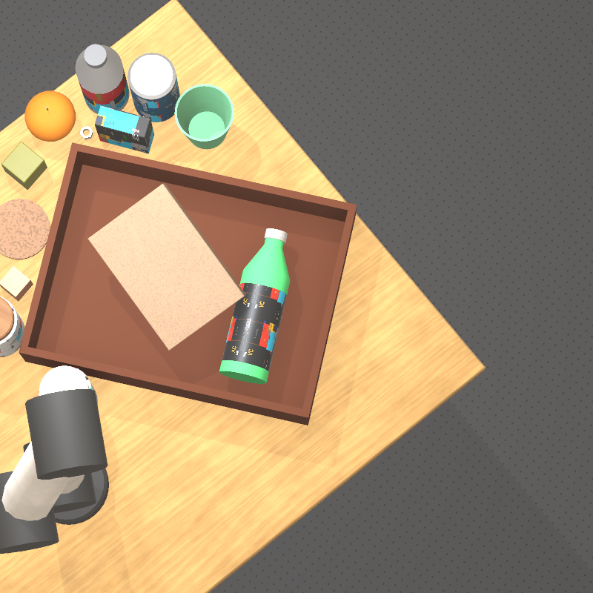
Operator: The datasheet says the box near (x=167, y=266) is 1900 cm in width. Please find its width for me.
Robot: About 13 cm, going by the photo. Is 1900 cm a typo?
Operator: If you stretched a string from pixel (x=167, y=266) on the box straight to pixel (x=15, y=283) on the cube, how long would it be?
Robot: 22 cm
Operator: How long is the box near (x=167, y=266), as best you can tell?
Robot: 19 cm
